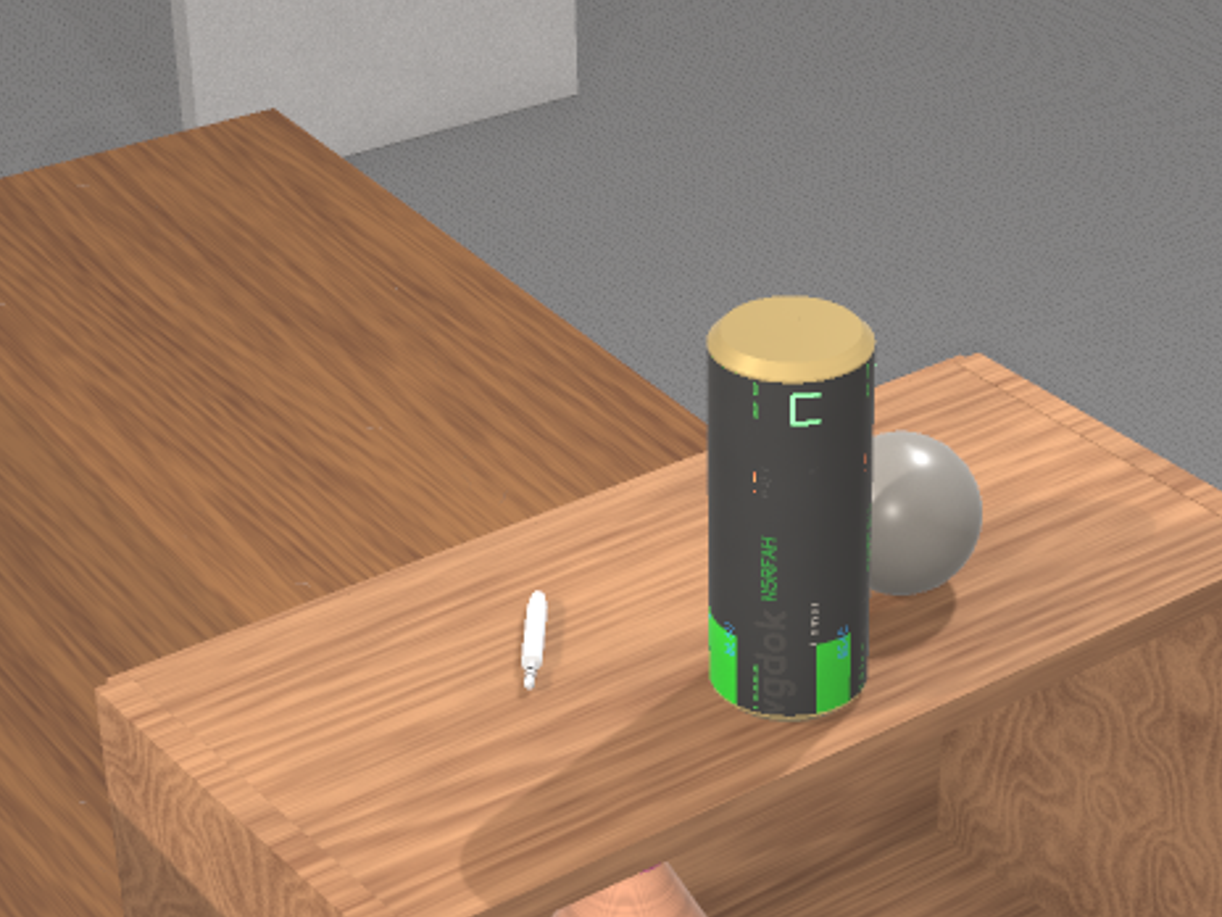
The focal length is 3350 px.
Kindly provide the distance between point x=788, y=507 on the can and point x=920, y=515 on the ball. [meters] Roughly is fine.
0.09 meters
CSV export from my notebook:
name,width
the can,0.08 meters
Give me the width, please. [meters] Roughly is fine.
0.08 meters
